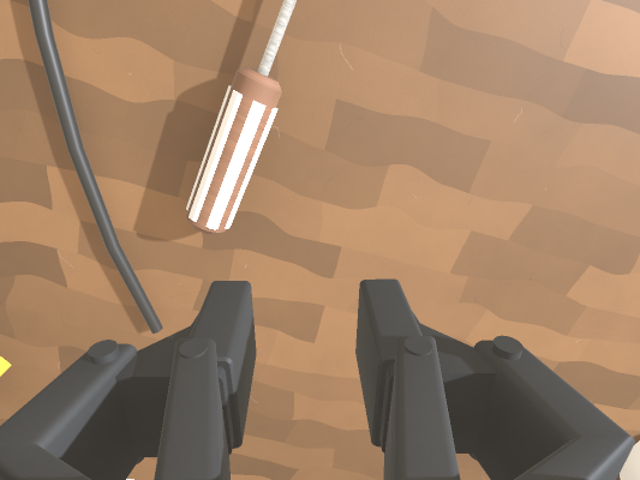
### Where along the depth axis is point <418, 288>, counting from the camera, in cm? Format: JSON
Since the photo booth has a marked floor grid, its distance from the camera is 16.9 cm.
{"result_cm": 16.9}

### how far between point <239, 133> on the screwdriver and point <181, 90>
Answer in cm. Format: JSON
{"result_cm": 2.9}

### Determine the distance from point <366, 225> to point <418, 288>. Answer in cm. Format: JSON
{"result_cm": 3.8}

